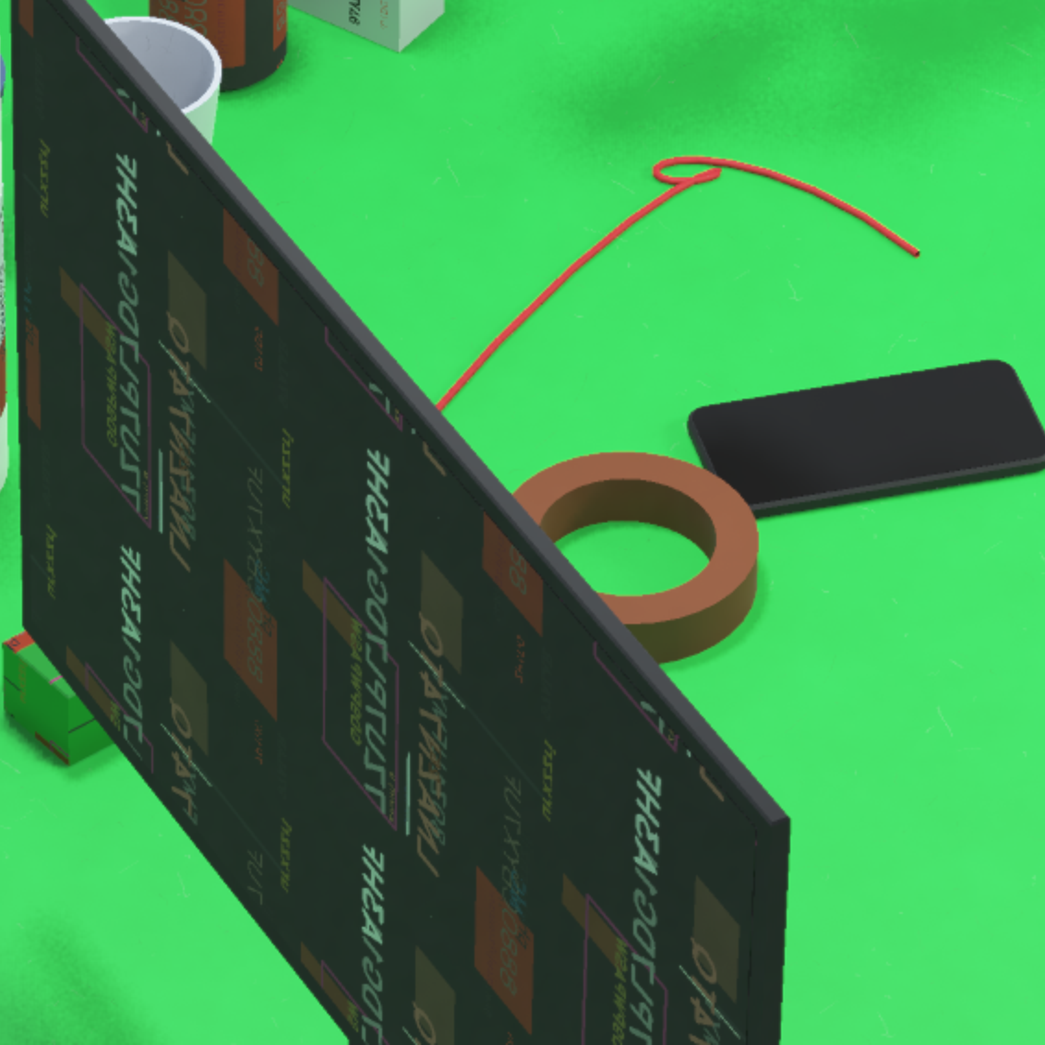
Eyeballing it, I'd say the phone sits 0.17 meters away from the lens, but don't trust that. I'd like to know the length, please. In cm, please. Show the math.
Distance ≈ 410.4 cm
Edges: (704, 466), (1034, 412)
Size in pixels = sqrt((1034 - 704)^2 + (466 - 412)^2) = 334 px
Focal length ≈ 9480 px
True size = distance * size in pixels / focal length = 410.4 * 334 / 9480 = 14.5 cm
